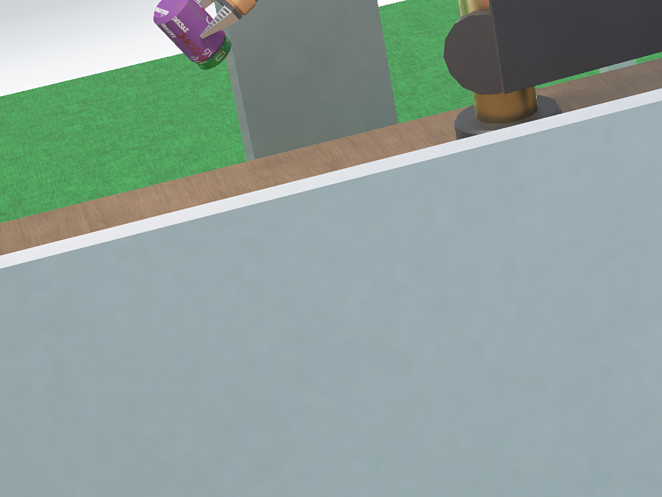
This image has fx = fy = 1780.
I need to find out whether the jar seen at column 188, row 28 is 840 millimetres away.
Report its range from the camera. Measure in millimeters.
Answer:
2331
